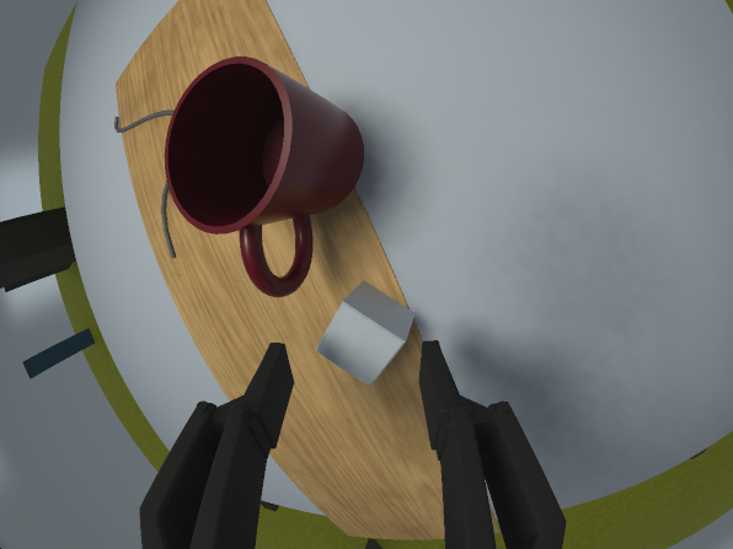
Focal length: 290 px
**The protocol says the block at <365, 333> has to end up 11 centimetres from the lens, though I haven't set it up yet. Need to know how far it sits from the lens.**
14.4 centimetres

